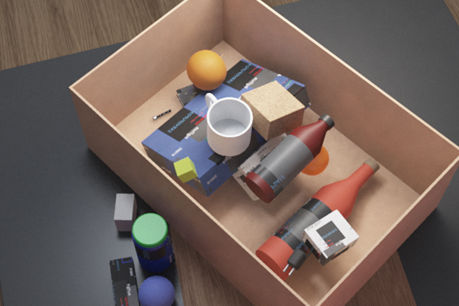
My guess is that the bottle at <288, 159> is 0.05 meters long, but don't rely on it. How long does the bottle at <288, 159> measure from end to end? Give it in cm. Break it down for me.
Distance ≈ 139.3 cm
Endpoints: (254, 193), (329, 117)
Span in pixels = √((329 - 254)² + (193 - 117)²) = 107 px
Focal length ≈ 760 px
Actual span = distance × span in pixels / focal length = 139.3 × 107 / 760 = 19.6 cm
